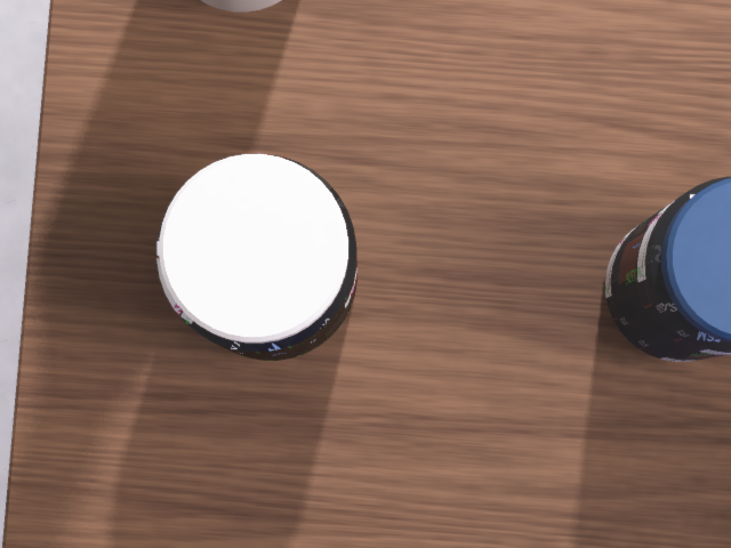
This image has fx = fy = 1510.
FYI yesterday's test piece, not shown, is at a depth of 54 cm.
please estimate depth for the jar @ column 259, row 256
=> about 62.3 cm
